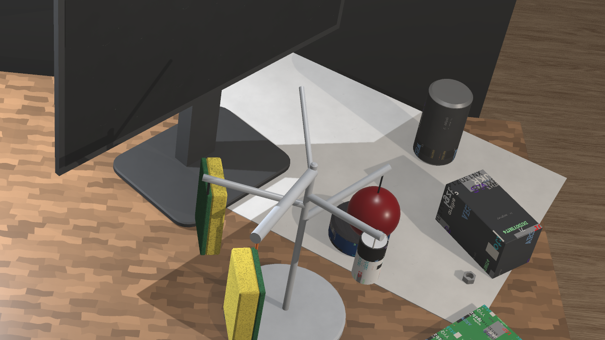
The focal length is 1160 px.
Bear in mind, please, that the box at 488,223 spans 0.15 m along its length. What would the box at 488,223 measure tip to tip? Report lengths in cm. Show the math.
Real span ≈ 15.0 cm (given)
Answer: 15.0 cm
